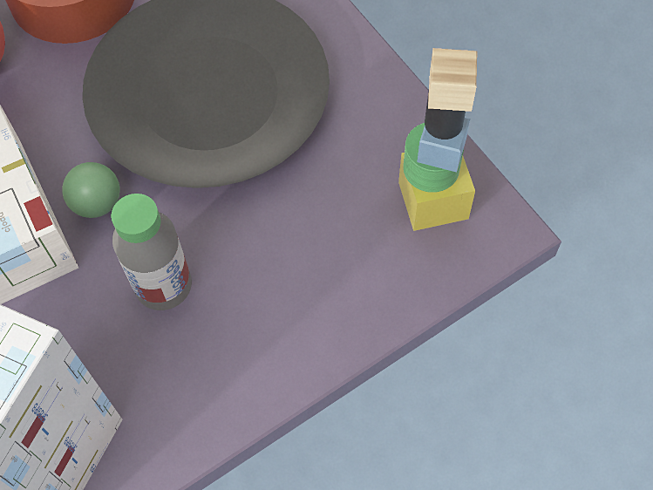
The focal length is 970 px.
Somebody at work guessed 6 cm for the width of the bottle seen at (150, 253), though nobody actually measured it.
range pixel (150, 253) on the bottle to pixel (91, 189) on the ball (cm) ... 11
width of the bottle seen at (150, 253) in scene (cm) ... 4
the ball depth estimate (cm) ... 72
